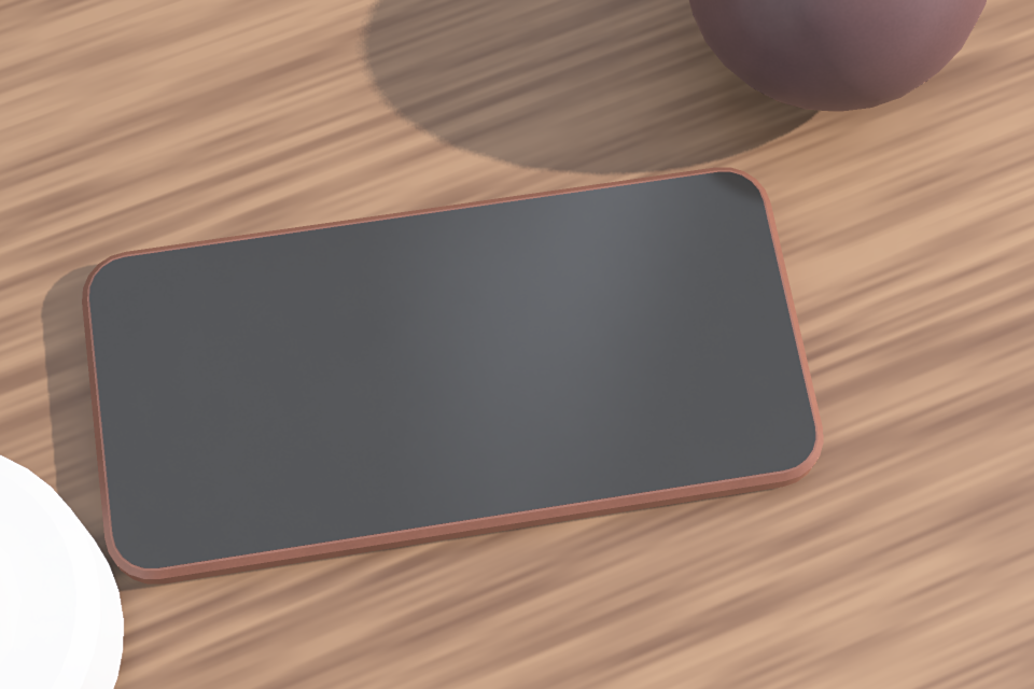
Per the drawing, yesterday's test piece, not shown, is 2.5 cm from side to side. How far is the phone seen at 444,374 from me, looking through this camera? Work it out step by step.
Actual size ≈ 15.9 cm
Edges: (93, 425), (796, 315)
Size in the image = √((796 - 93)² + (425 - 315)²) = 712 px
Focal length ≈ 1900 px
Distance = focal length × actual size / size in the image = 1900 × 15.9 / 712 = 42.4 cm
